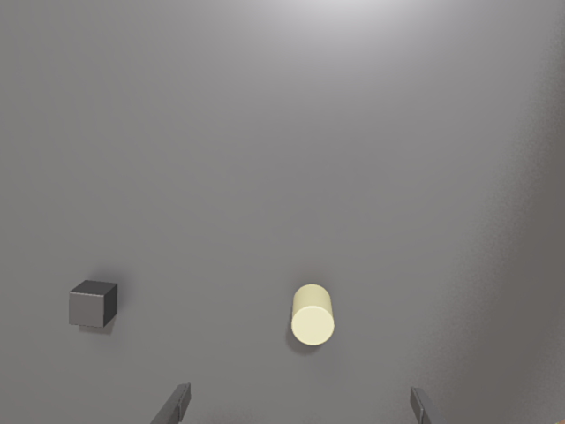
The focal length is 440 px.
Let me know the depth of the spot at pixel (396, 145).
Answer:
0.39 m or so.
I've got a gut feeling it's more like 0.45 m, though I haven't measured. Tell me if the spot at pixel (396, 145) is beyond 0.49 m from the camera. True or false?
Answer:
false
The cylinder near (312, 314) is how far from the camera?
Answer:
Estimated at 0.37 m.
